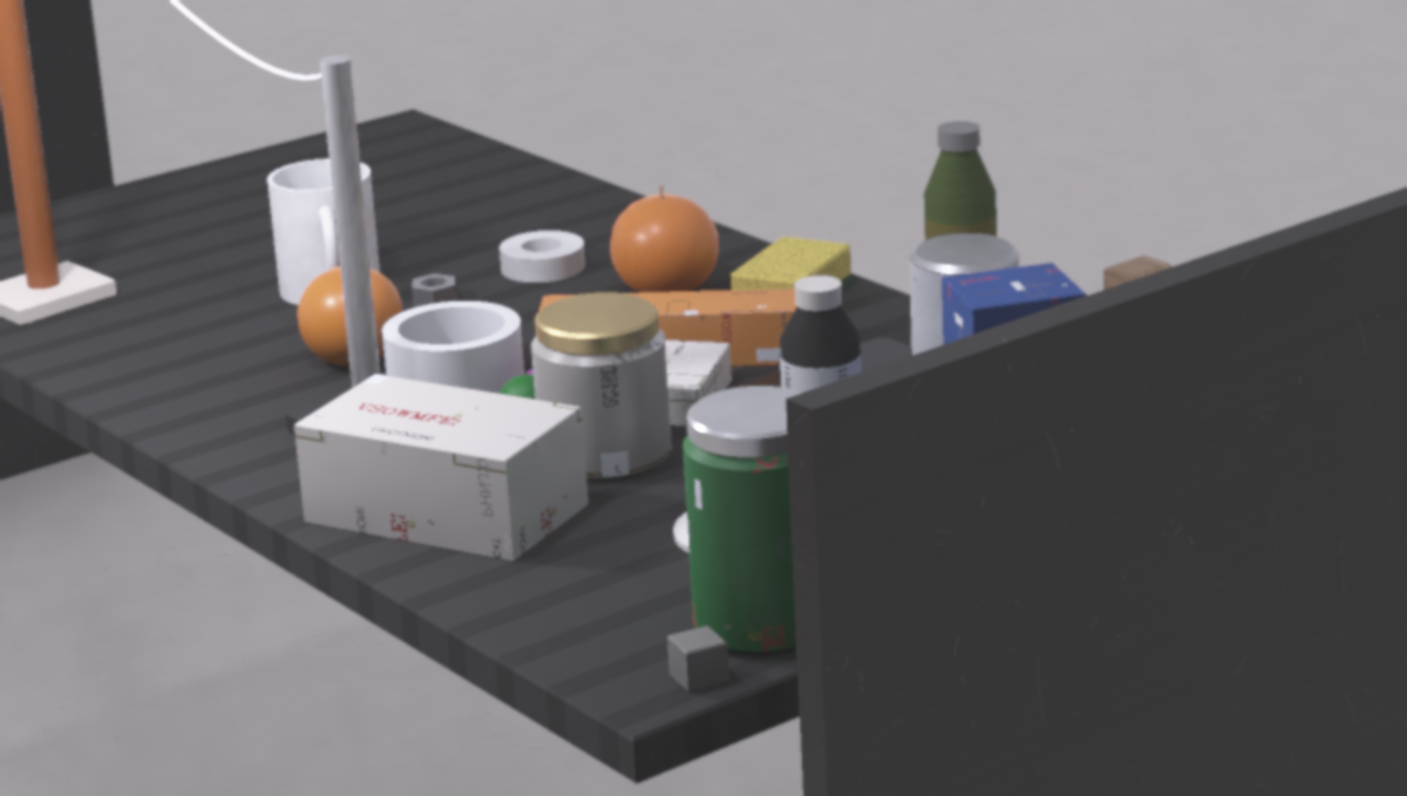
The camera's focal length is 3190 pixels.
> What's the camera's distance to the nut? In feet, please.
Roughly 7.9ft from the viewpoint.
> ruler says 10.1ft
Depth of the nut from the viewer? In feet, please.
The camera is 10.1ft from the nut.
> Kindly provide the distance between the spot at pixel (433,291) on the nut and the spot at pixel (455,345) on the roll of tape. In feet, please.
Straight line: 0.9ft.
